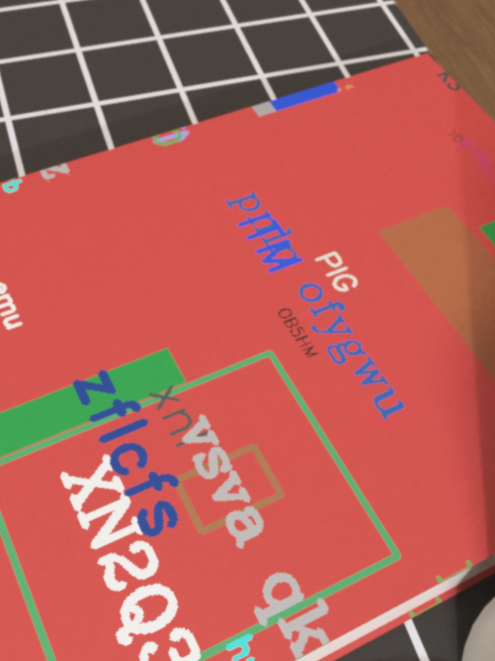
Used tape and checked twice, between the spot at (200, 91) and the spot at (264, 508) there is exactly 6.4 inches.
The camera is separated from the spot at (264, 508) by 6.8 inches.
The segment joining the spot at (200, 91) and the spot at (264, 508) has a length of 6.4 inches.
